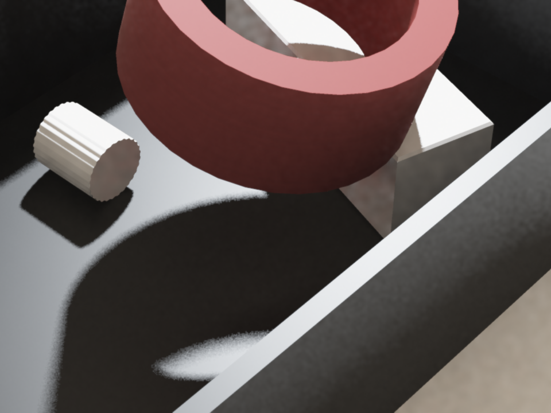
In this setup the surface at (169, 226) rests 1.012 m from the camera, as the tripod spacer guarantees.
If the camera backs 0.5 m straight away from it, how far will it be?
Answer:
1.512 m
